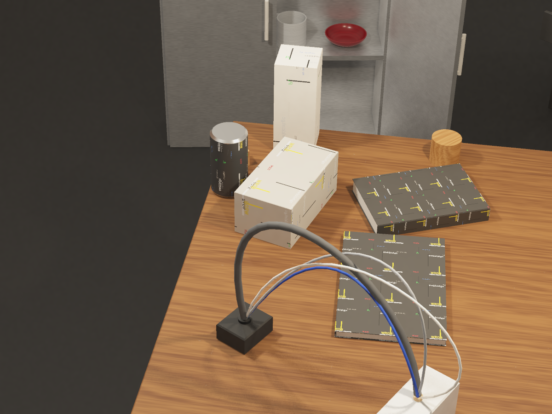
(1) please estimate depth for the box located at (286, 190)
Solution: 1.87m
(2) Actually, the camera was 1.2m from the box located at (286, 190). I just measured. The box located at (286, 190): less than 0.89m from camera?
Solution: no
